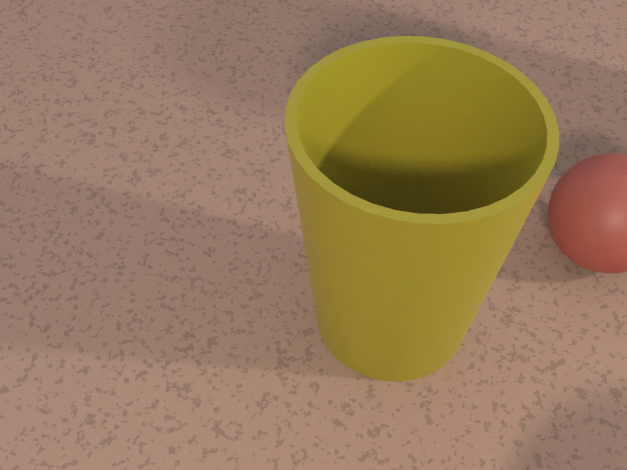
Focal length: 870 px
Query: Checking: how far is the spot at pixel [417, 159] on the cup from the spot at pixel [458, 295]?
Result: approx 54 millimeters
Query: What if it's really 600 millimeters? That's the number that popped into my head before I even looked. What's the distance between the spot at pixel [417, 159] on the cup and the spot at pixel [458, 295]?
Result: Just about 54 millimeters.
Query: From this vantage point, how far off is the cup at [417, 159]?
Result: It's 269 millimeters away.
